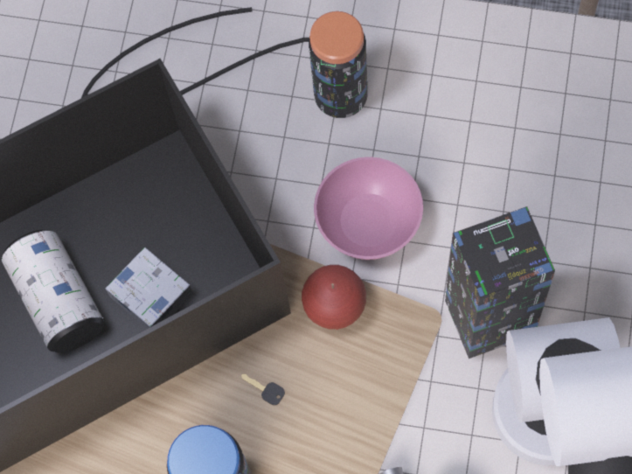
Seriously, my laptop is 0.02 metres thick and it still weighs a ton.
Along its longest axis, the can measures 0.13 metres.
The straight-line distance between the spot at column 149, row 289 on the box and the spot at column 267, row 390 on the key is 0.17 metres.
